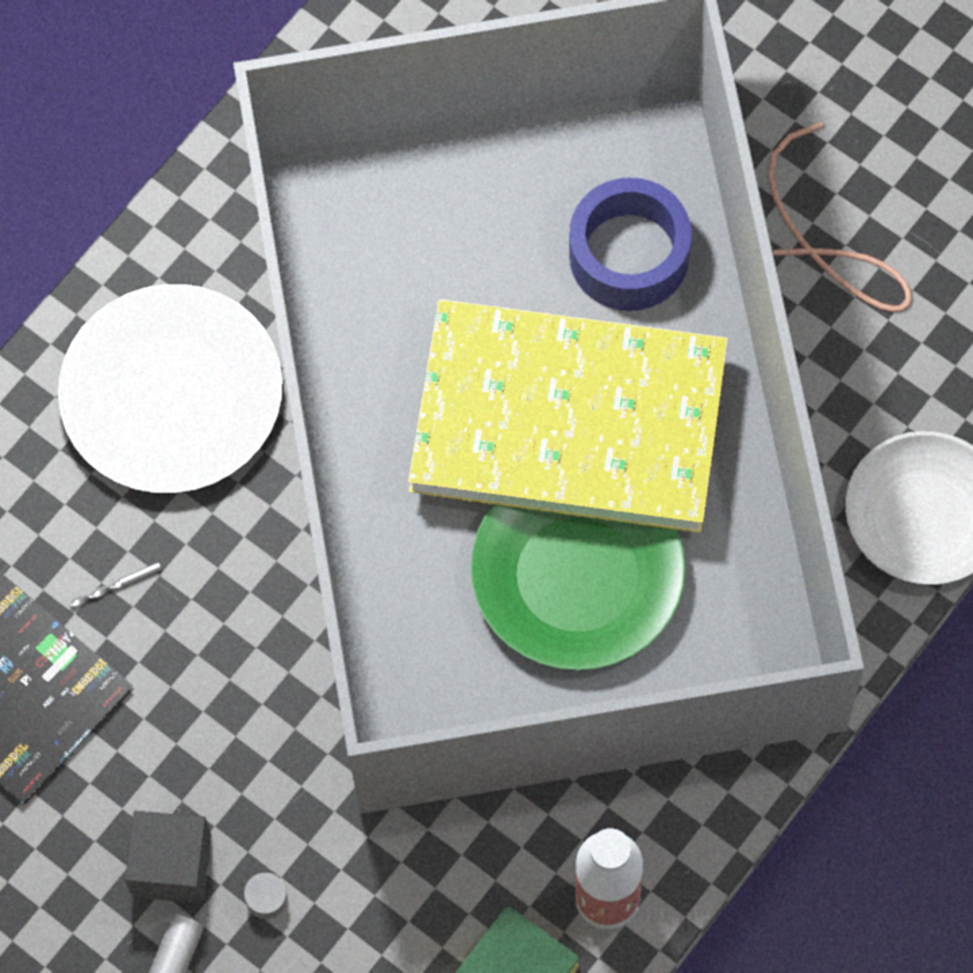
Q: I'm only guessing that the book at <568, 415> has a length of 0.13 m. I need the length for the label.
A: ~0.24 m
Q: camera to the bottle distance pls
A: ~2.68 m
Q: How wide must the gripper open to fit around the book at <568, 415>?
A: ~0.17 m
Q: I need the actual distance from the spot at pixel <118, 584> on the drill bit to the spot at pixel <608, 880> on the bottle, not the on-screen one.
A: ~0.51 m
